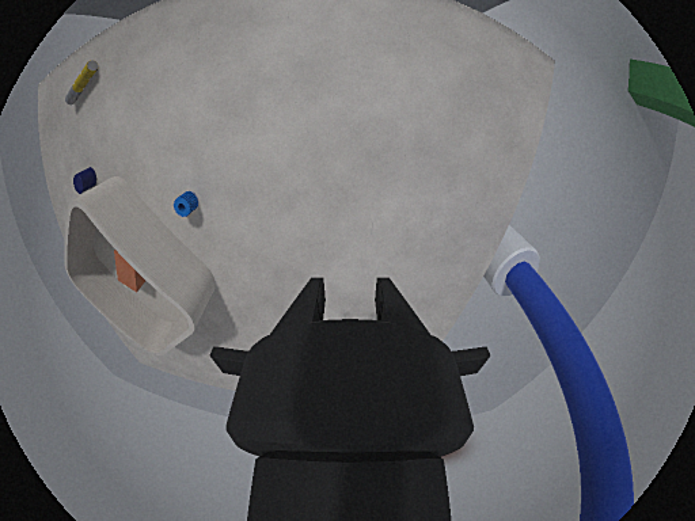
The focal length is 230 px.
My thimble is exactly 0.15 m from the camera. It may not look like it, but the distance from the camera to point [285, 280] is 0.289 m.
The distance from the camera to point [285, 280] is 0.289 m.
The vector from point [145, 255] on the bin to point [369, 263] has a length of 0.265 m.
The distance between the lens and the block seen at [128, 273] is 0.232 m.
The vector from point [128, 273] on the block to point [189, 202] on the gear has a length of 0.172 m.
